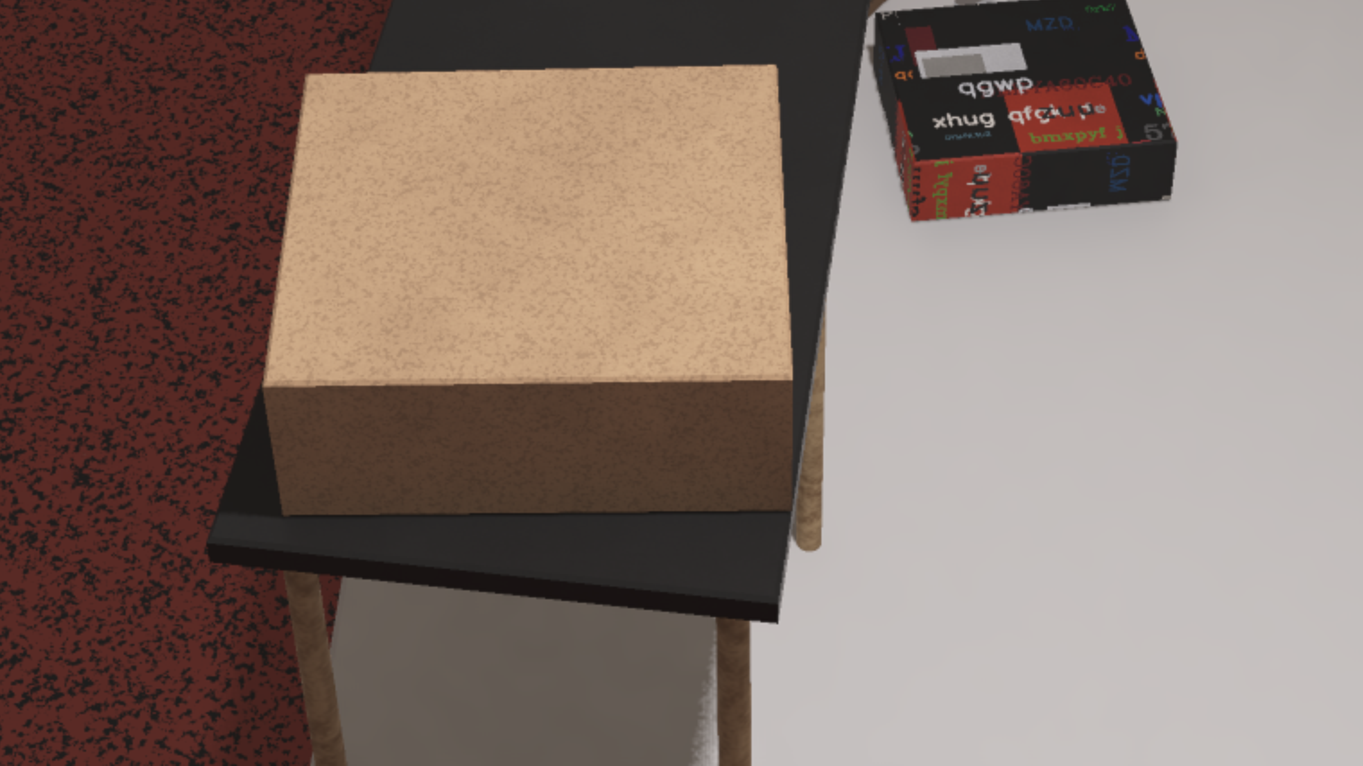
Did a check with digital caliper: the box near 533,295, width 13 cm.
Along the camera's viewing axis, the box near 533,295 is 74 cm out.
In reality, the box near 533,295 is 13 cm wide.
